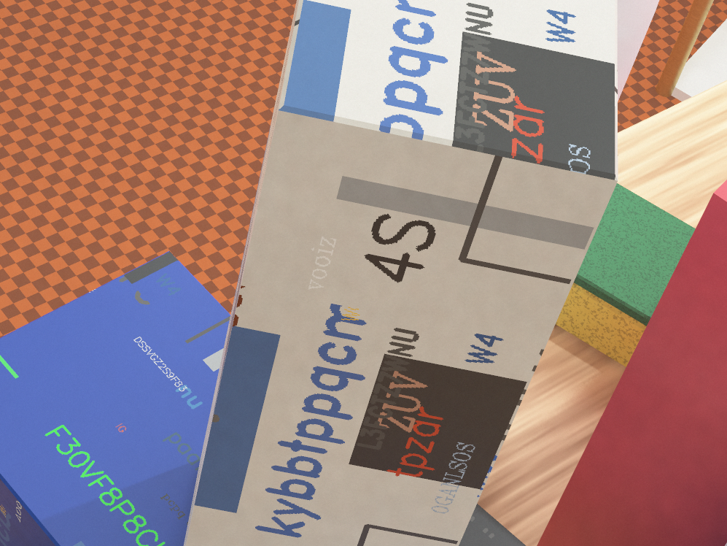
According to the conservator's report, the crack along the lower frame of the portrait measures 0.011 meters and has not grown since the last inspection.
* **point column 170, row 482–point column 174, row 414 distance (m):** 0.025
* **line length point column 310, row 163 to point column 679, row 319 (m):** 0.271
